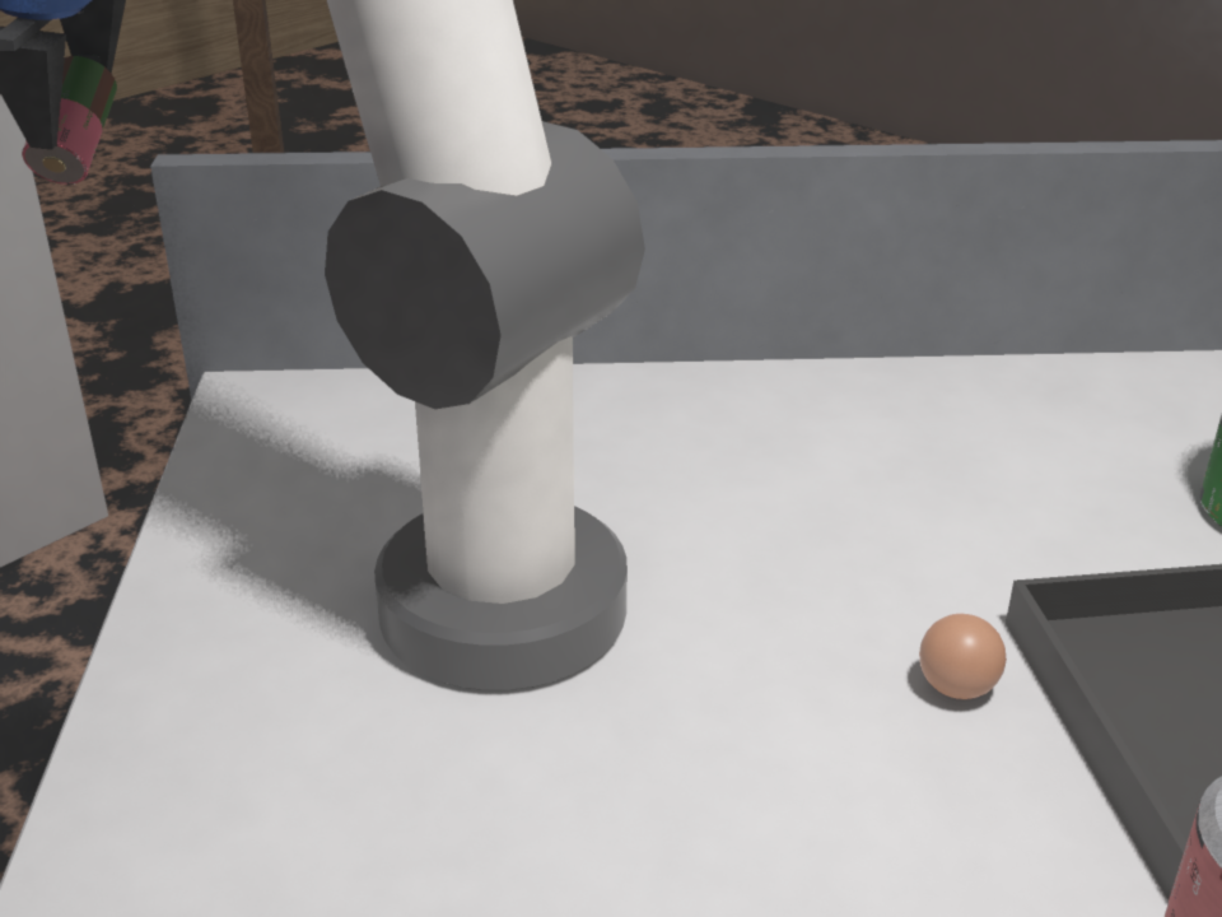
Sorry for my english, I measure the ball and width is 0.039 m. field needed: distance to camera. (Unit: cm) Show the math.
Real size ≈ 3.9 cm (your figure)
Endpoints: (919, 656), (1006, 656)
Apparent size = 1006 - 919 = 87 px
Focal length ≈ 1410 px
Distance from the camera = focal length · real size / apparent size = 1410 · 3.9 / 87 = 63.2 cm
